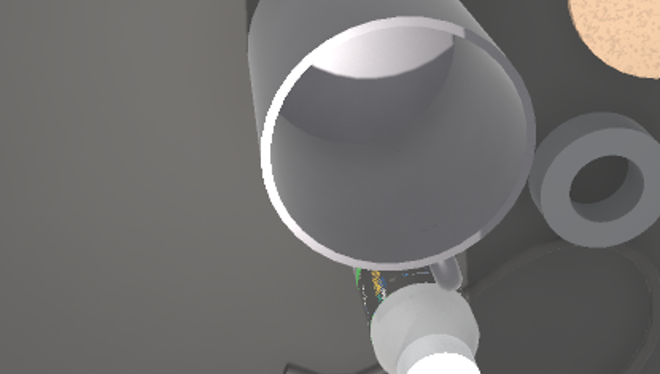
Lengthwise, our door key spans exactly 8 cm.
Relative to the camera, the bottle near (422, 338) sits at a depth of 41.3 cm.
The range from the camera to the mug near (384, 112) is 46.4 cm.
